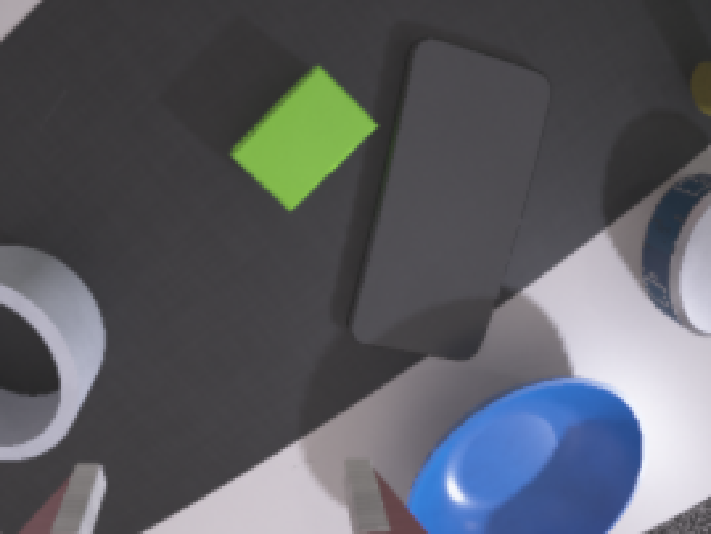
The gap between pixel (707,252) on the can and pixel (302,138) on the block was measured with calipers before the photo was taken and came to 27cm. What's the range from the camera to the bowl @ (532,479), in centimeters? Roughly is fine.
Measured from the camera, the bowl @ (532,479) is 42cm away.
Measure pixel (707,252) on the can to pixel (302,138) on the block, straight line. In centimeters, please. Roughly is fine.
The Euclidean distance from pixel (707,252) on the can to pixel (302,138) on the block measures 27cm.
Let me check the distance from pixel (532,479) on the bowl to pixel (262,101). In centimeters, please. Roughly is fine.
As the crow flies, pixel (532,479) on the bowl to pixel (262,101) is 34cm.
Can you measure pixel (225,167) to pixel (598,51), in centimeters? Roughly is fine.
The vector from pixel (225,167) to pixel (598,51) has a length of 24cm.
